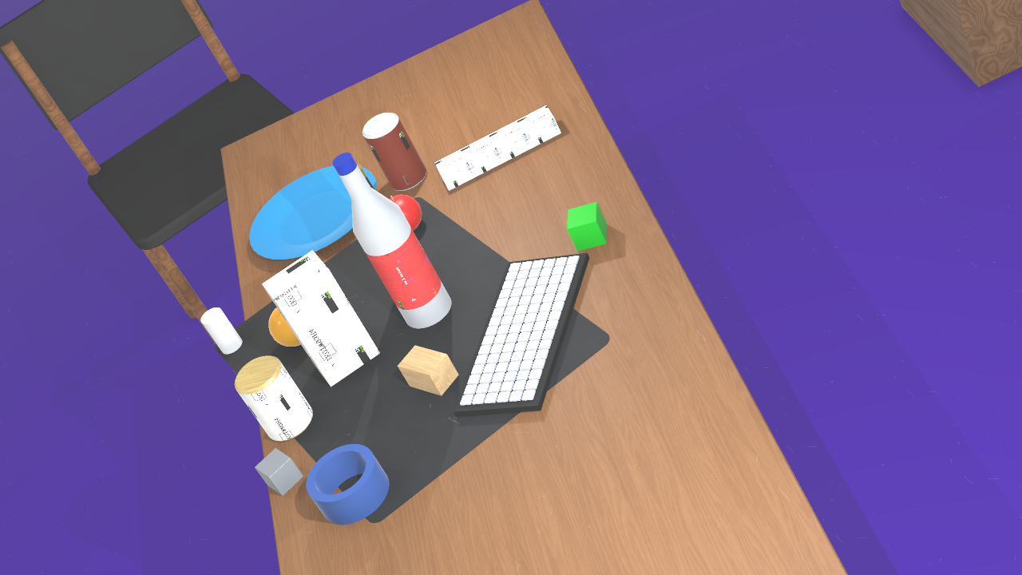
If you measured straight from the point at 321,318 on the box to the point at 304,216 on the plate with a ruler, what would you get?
0.47 m

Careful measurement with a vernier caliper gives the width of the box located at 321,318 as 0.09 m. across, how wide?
0.09 m

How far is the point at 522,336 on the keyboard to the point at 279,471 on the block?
0.39 m

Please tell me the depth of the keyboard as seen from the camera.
2.3 m

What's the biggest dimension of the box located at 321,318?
0.19 m

